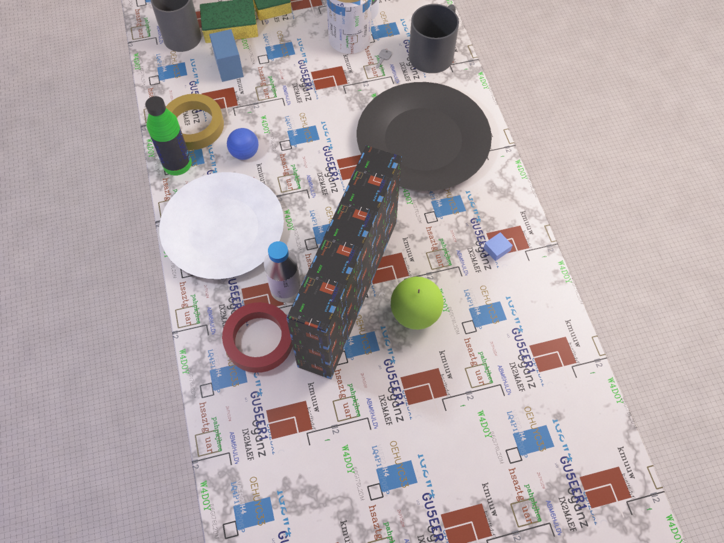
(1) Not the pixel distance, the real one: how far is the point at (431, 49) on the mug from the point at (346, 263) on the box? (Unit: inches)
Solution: 21.8 in
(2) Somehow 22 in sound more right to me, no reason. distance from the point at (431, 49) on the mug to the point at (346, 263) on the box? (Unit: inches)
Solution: 21.8 in
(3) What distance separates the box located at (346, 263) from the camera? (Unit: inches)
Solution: 41 in
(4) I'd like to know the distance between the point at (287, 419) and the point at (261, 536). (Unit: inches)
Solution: 6.8 in
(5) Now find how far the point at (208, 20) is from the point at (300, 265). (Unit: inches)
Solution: 21.7 in
